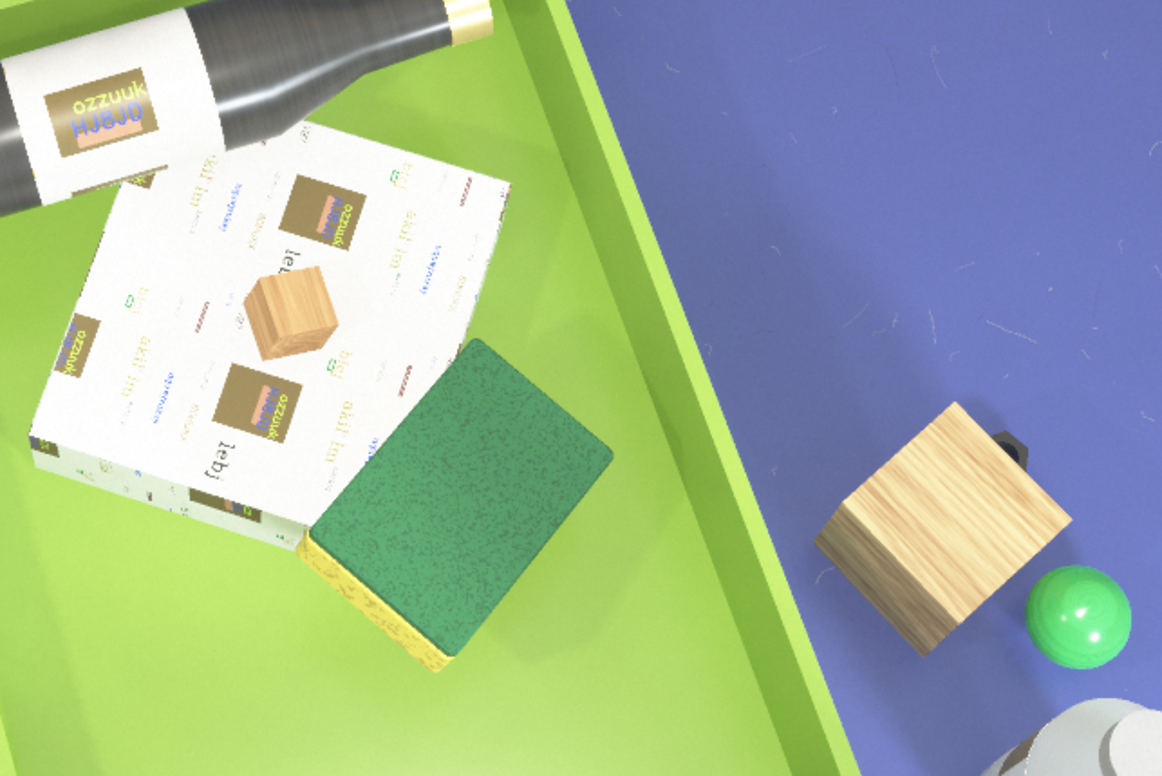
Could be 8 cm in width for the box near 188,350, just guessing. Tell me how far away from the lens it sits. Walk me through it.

Actual size ≈ 14.4 cm
Endpoints: (90, 265), (436, 378)
Size in pixels = √((436 − 90)² + (378 − 265)²) = 364 px
Focal length ≈ 2850 px
Distance = focal length × actual size ÷ size in pixels = 2850 × 14.4 ÷ 364 = 112.7 cm
